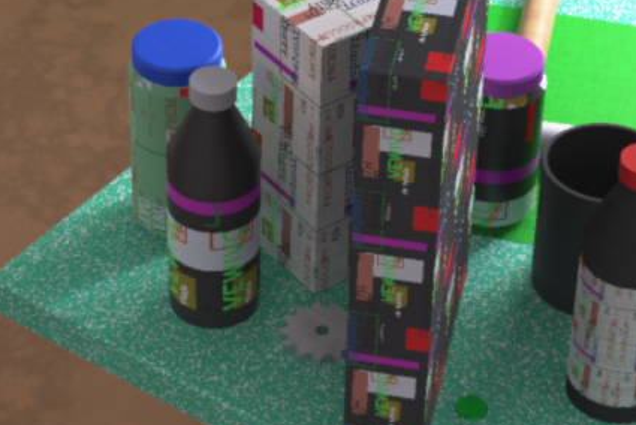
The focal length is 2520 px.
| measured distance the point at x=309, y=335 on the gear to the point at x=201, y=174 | 0.14 metres |
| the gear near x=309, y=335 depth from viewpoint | 1.64 metres |
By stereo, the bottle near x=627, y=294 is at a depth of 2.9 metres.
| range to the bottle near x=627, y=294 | 2.9 metres |
